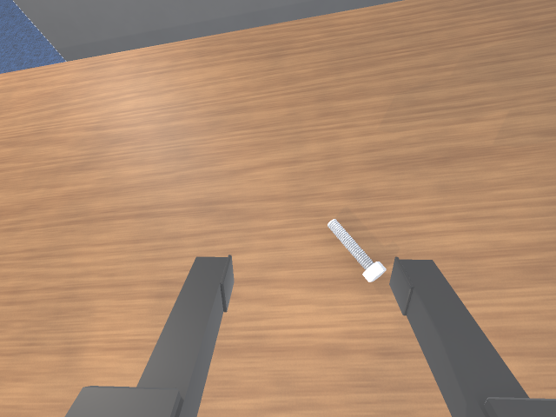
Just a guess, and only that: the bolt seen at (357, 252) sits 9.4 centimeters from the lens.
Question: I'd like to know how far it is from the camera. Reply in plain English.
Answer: Approximately 19.5 centimeters.

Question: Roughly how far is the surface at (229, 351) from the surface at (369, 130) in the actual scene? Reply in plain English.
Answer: Approximately 20.1 centimeters.

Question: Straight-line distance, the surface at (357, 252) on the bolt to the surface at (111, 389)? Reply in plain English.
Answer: That's roughly 15.7 centimeters.

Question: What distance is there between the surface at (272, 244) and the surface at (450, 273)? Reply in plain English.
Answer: I'd say 11.8 centimeters.

